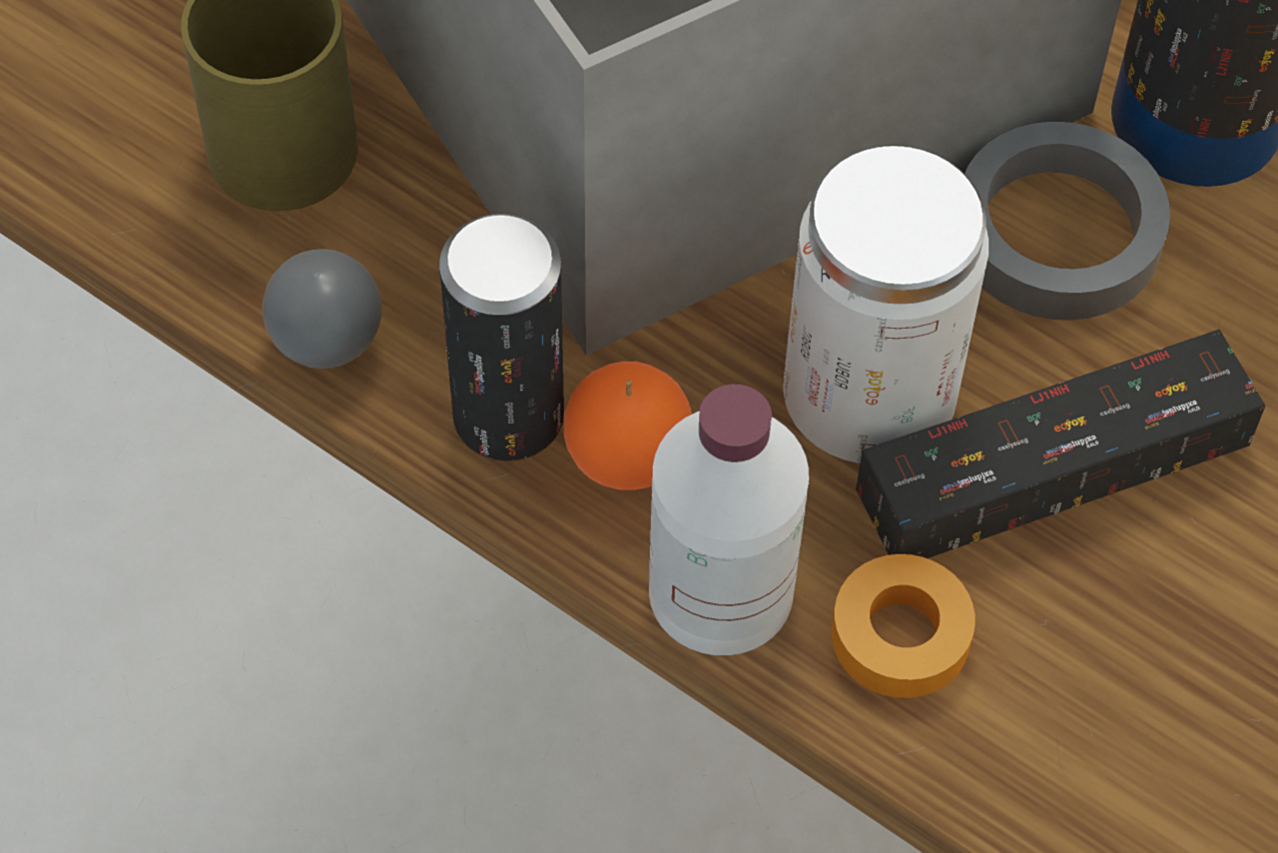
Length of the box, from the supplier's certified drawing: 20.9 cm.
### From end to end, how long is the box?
20.9 cm.

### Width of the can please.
5.6 cm.

